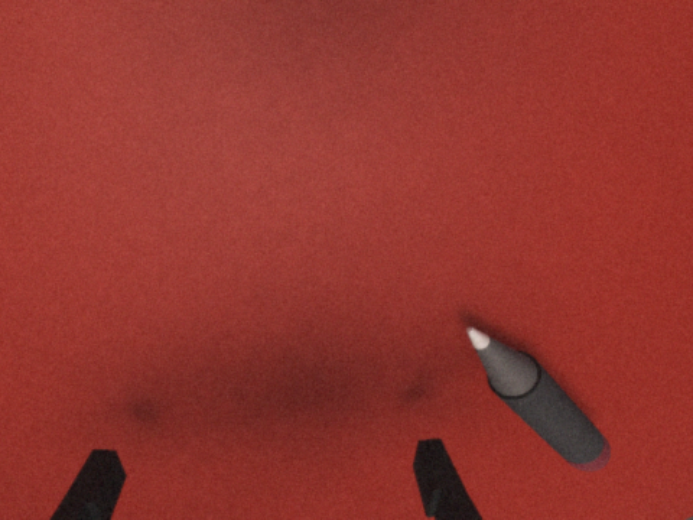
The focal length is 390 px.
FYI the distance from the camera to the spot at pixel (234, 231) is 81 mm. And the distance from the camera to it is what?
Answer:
81 mm
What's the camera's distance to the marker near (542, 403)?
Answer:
104 mm
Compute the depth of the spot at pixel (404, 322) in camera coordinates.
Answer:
102 mm
